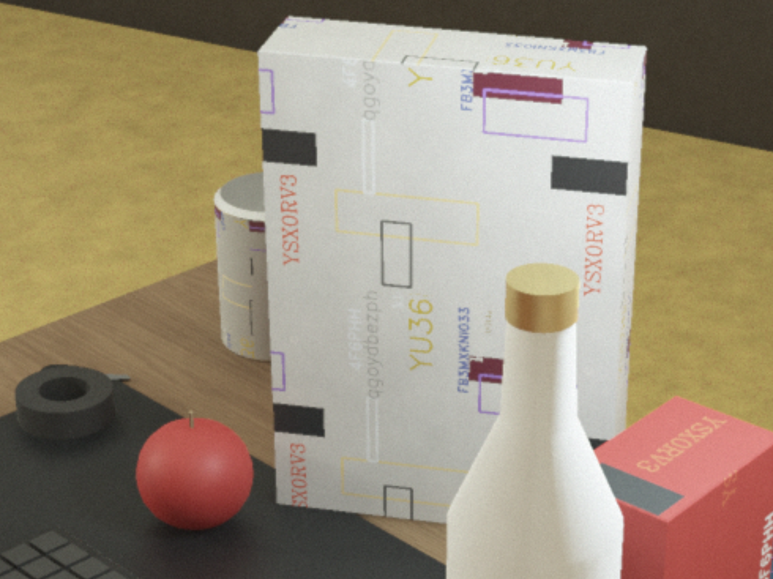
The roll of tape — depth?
Maybe 133 centimeters.
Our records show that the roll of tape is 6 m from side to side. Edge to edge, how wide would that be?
It looks closer to 6 centimeters, so I'd double-check that 6 m.
